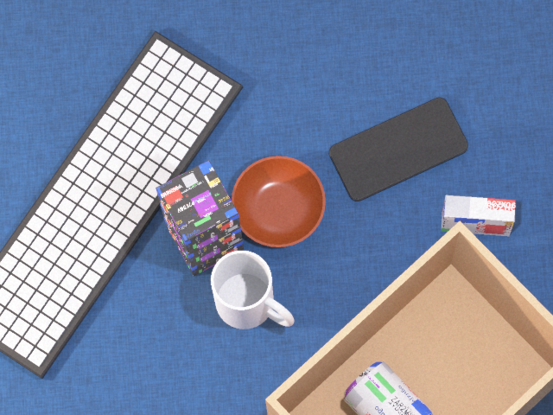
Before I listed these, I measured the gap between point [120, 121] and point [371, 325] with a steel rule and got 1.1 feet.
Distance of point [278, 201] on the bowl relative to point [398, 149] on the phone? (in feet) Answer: 0.4
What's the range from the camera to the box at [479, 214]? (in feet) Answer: 7
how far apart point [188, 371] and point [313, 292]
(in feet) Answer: 0.5
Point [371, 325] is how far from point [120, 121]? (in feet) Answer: 1.1
